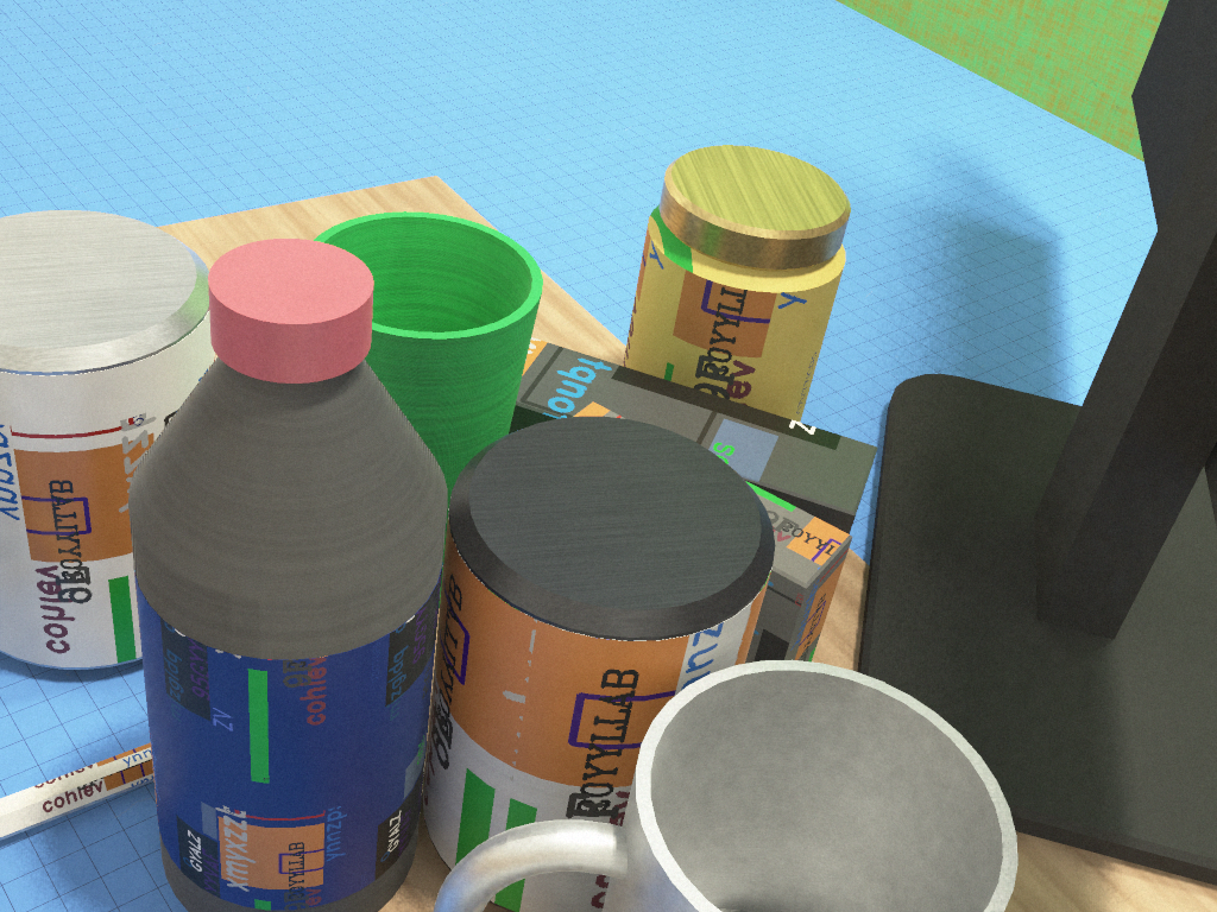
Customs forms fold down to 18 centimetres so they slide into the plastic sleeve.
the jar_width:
7 centimetres
